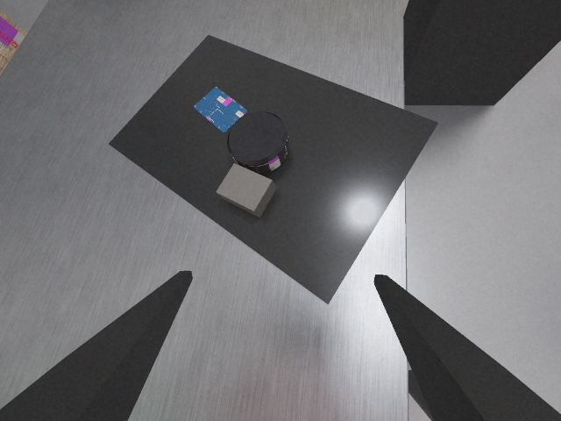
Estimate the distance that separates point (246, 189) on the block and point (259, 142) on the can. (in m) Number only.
0.07
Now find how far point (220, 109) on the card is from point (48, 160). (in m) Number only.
0.33
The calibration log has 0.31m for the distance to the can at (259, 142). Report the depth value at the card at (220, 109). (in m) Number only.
0.39
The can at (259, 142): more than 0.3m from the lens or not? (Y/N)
Y.
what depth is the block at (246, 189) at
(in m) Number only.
0.3
